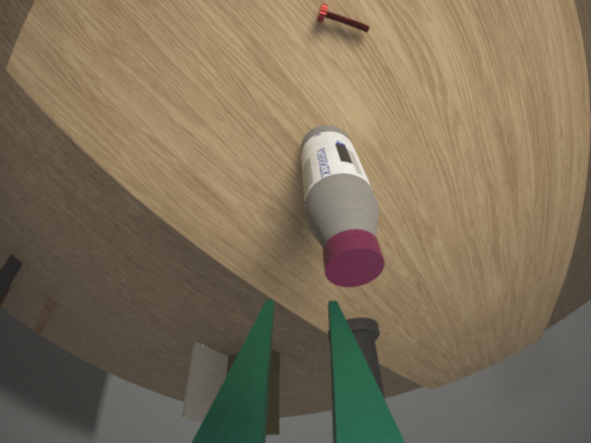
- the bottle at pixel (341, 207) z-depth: 14.1 cm.
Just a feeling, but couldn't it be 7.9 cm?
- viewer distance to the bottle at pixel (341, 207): 14.1 cm.
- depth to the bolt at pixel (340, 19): 15.3 cm.
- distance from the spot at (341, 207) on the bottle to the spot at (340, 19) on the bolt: 13.3 cm.
